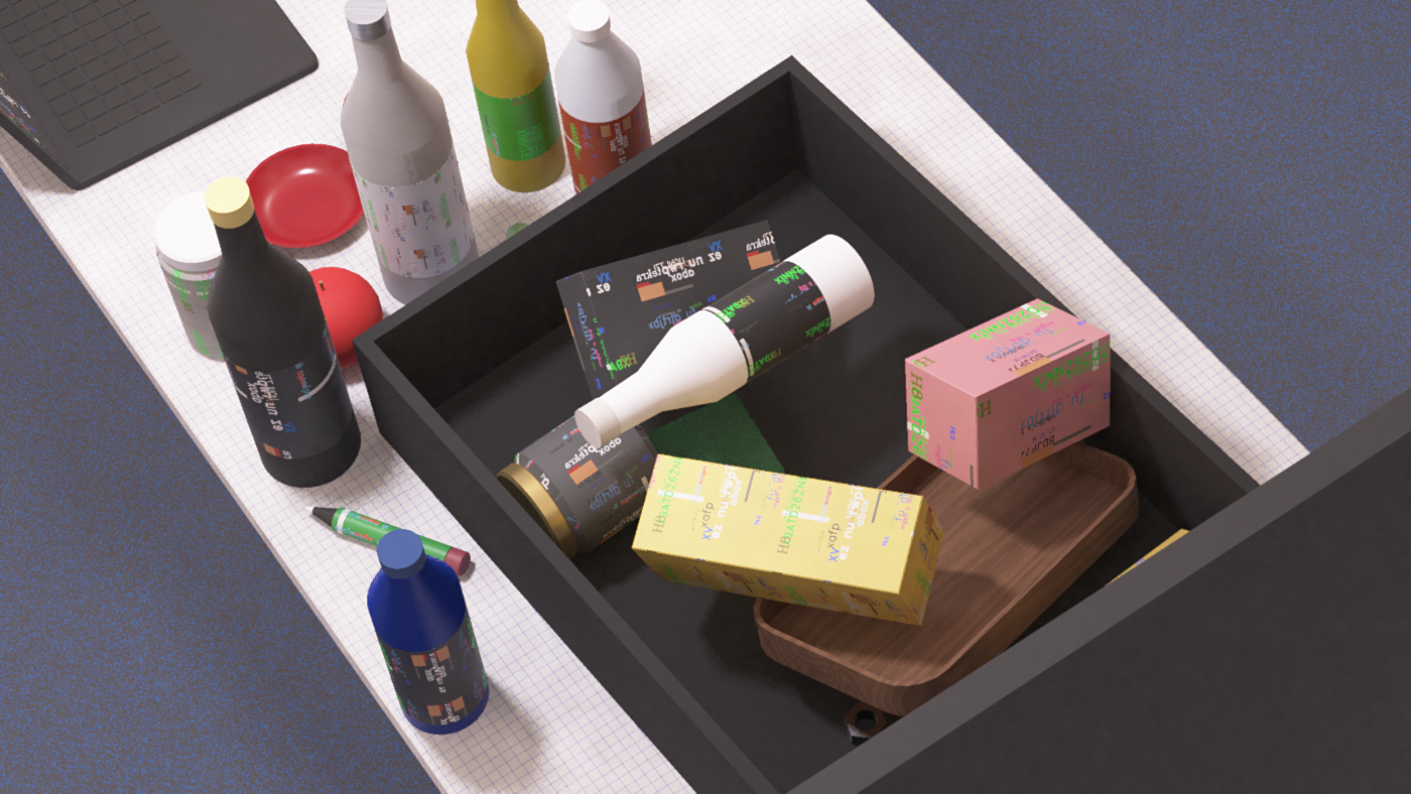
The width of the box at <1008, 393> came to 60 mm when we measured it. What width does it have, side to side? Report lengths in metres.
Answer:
0.06 m
